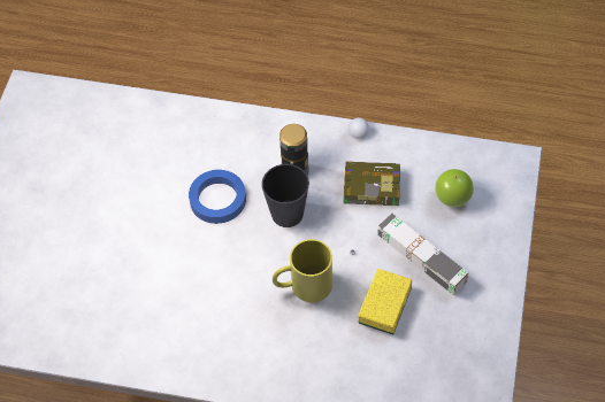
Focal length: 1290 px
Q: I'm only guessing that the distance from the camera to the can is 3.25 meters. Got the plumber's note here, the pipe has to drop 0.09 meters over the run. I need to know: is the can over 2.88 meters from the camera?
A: no
